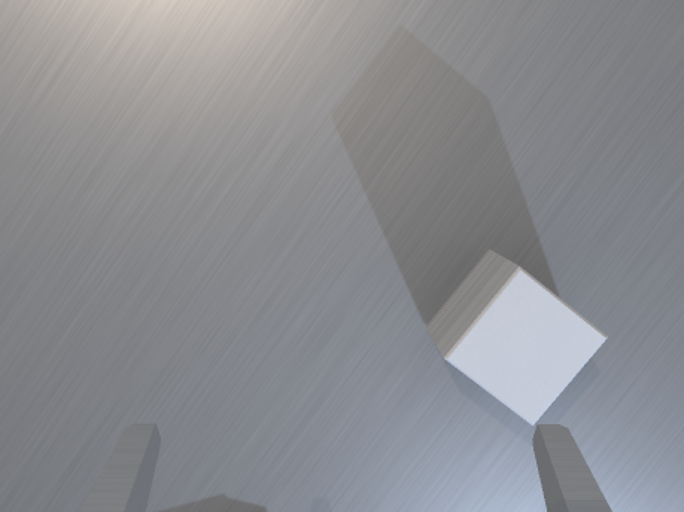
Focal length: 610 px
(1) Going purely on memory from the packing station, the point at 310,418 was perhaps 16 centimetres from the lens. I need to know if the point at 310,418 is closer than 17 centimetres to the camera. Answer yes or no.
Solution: no
